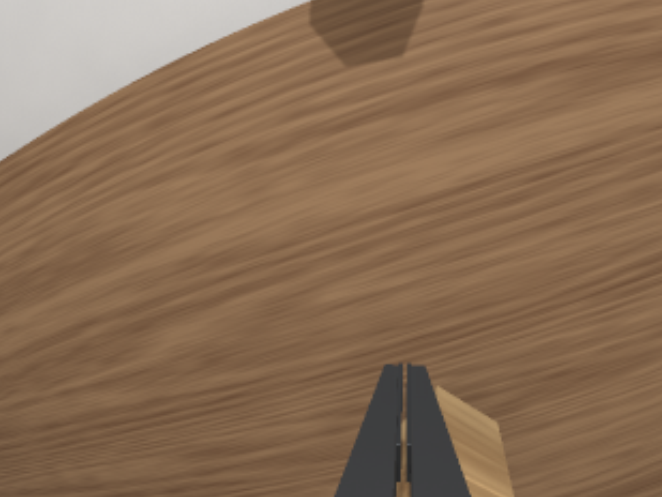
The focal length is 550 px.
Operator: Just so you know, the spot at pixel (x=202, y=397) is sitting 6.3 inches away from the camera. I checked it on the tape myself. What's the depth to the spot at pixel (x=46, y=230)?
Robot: About 5.8 inches.
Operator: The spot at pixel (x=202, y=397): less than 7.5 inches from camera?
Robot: Yes.
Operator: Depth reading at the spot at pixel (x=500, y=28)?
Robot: About 4.5 inches.
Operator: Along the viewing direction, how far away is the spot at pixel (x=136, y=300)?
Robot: About 6 inches.
